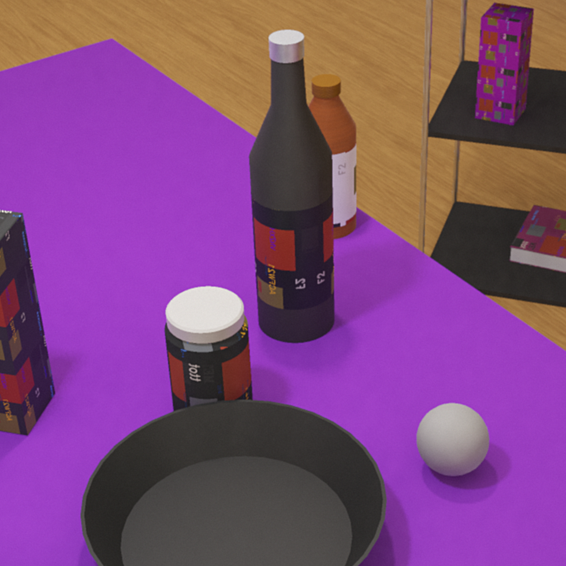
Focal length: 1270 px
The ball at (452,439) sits 41 in from the camera.
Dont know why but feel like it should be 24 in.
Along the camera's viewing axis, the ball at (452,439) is 41 in out.
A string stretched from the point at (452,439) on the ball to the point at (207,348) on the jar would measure 9 in.
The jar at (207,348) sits 42 in from the camera.
